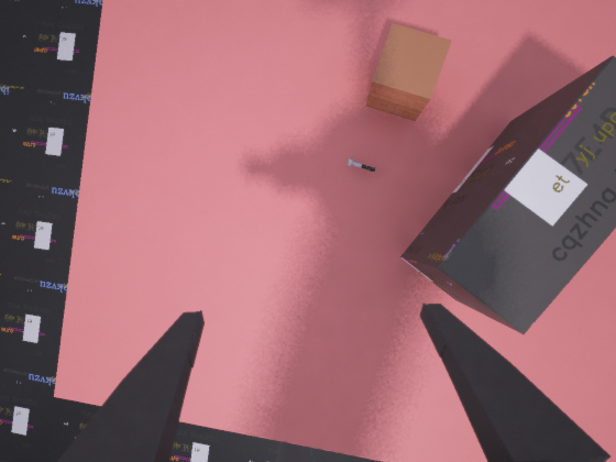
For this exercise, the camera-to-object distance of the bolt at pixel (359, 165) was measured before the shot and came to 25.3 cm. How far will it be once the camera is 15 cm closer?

10.3 cm

